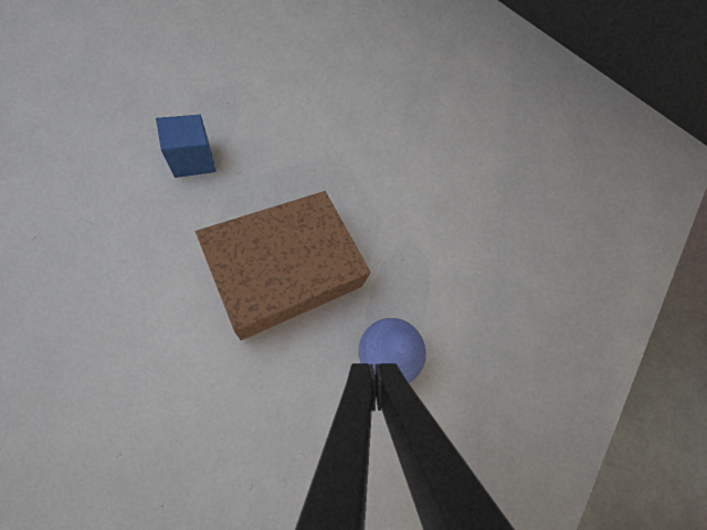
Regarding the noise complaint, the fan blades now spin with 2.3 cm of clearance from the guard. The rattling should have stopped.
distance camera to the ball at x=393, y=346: 22.2 cm.
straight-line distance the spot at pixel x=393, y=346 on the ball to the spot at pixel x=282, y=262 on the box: 10.6 cm.
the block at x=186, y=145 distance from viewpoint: 27.2 cm.
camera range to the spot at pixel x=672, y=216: 41.6 cm.
